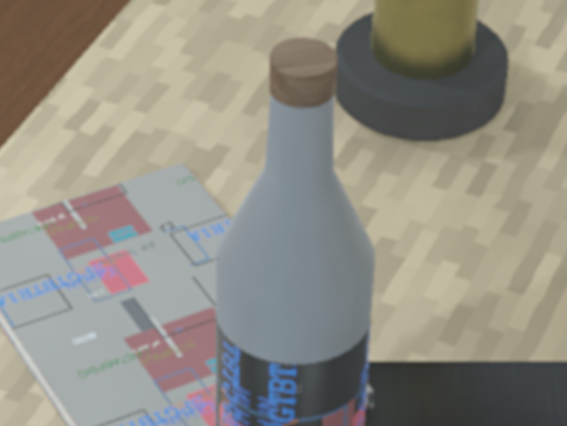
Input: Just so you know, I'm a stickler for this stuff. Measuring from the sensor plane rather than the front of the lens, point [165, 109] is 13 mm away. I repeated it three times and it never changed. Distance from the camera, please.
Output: I think there's been a mix-up: it looks like 1422 mm, not 13 mm.
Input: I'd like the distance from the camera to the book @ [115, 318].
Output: 1244 mm
